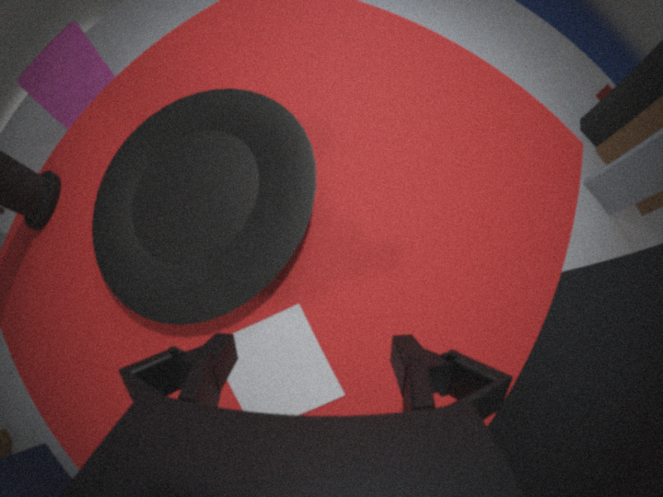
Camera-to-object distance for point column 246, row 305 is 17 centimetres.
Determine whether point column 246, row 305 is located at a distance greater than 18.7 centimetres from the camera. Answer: no
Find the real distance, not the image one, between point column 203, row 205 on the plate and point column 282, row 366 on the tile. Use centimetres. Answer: 12.7 centimetres
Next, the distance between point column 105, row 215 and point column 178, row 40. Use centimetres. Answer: 25.8 centimetres
